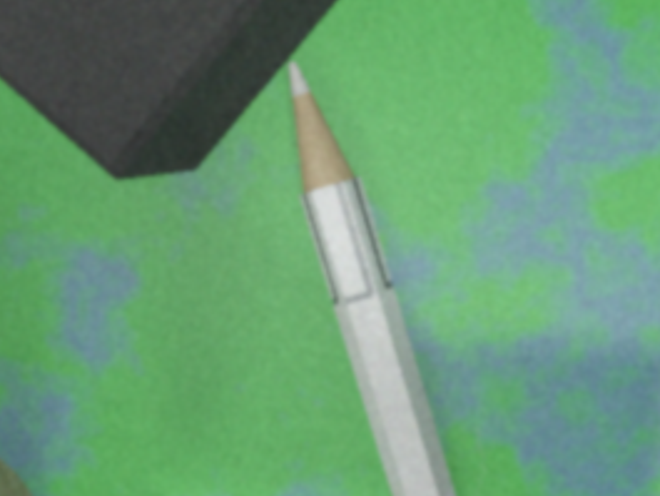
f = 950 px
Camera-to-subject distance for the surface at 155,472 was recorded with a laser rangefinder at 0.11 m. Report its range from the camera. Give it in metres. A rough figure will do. 0.11
